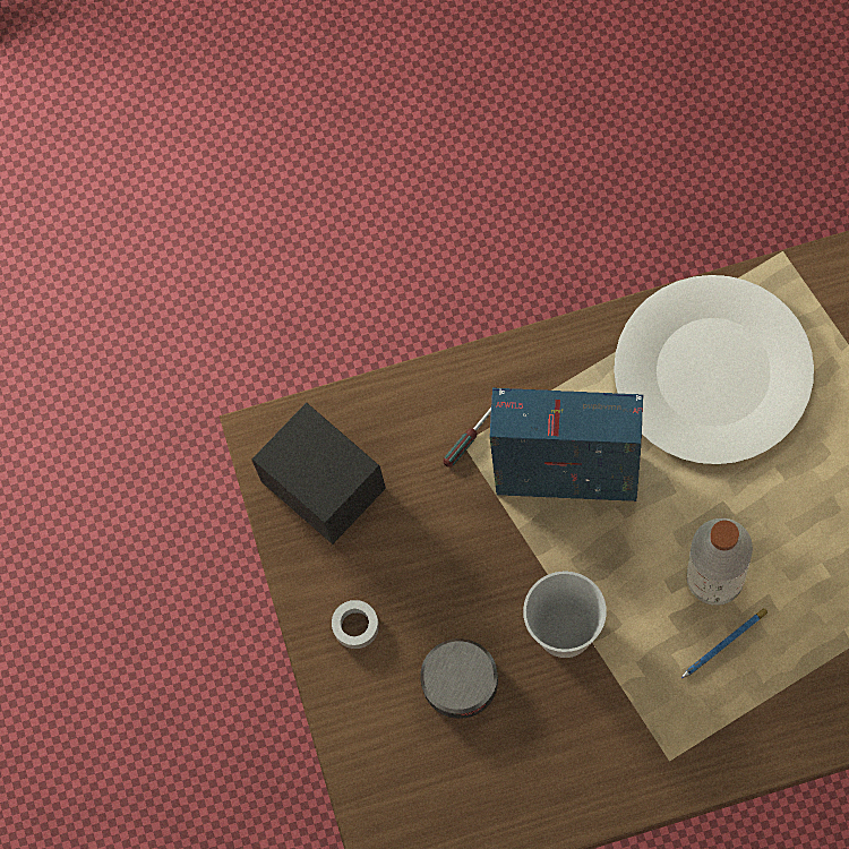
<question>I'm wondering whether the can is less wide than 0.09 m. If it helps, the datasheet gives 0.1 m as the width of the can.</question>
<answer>No.</answer>
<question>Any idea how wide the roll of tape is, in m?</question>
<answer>0.06 m.</answer>
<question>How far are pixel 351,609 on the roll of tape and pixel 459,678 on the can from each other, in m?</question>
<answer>0.18 m.</answer>
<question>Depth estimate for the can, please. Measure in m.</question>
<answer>3.17 m.</answer>
